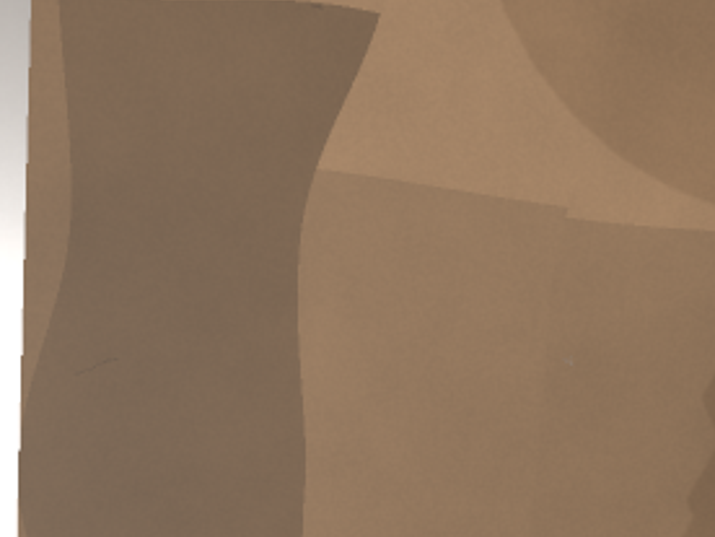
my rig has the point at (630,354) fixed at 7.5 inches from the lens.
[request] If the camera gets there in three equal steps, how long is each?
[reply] That comes to 2.5 inches.
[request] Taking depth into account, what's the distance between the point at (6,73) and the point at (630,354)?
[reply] From the point at (6,73) to the point at (630,354) it is 4.4 inches.
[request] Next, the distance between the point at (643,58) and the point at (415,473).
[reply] As the crow flies, the point at (643,58) to the point at (415,473) is 3.2 inches.
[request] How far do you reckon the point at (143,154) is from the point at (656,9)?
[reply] Taking depth into account, the point at (143,154) and the point at (656,9) are 3.4 inches apart.
